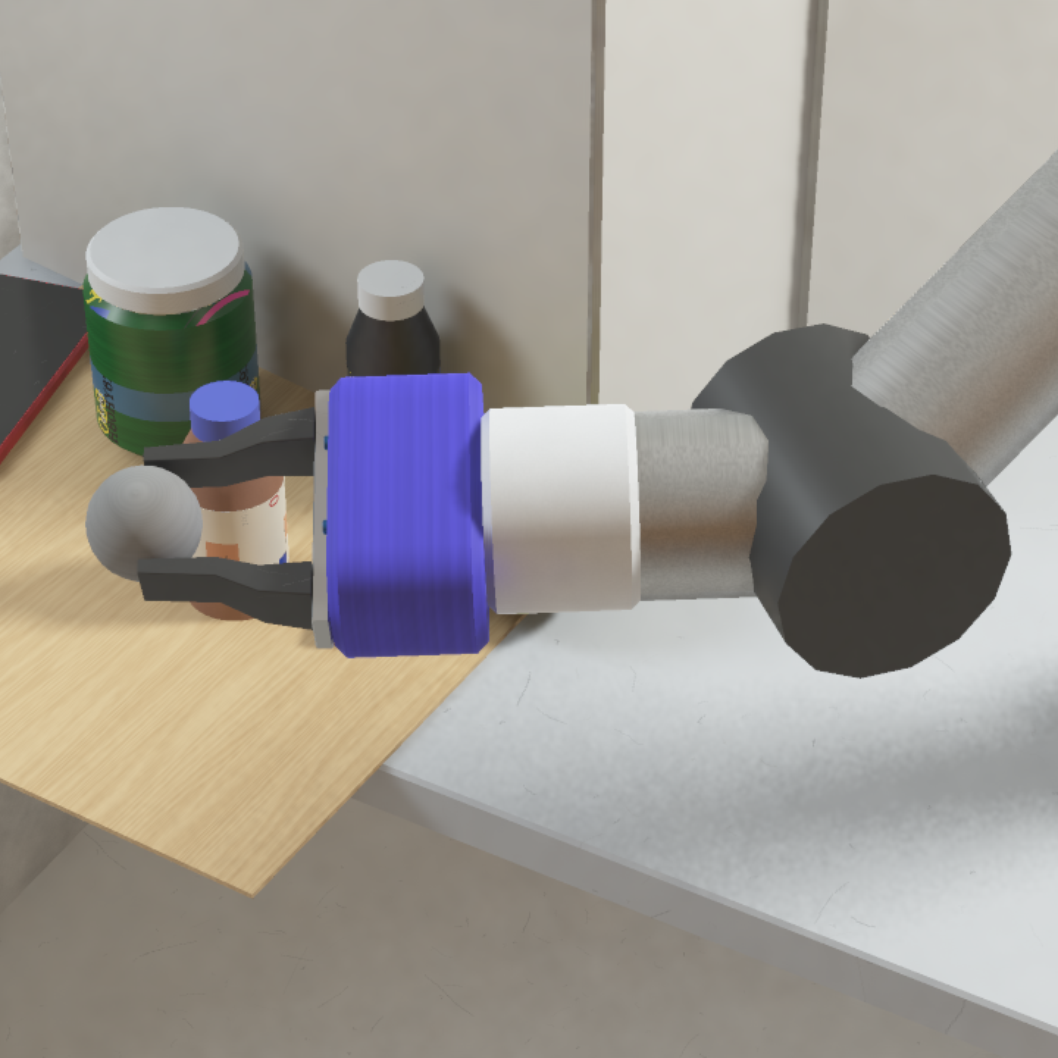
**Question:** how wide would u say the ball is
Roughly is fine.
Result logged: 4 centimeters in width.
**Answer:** 4 centimeters.

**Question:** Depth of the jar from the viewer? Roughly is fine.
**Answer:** About 145 centimeters.

